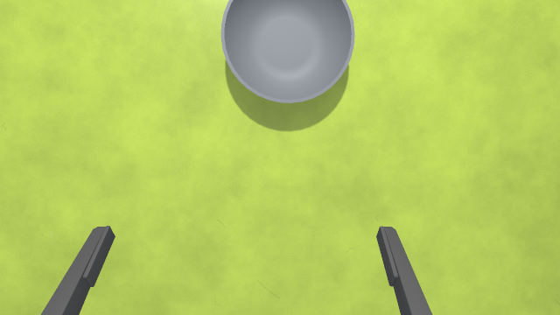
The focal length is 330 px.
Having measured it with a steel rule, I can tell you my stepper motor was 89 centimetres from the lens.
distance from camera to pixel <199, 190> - 33.7 centimetres
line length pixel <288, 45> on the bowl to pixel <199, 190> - 16.7 centimetres
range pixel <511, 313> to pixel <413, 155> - 20.9 centimetres
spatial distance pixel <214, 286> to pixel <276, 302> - 6.7 centimetres
